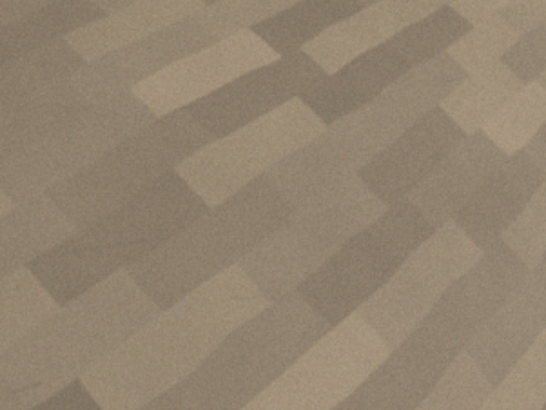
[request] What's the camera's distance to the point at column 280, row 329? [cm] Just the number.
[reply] 23.9
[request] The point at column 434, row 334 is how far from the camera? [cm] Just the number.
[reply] 25.8
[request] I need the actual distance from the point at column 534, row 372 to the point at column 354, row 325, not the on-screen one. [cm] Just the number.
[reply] 9
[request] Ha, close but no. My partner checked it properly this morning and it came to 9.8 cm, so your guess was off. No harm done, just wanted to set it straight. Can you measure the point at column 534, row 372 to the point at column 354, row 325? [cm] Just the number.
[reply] 9.8
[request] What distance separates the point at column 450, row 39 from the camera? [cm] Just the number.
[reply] 39.6
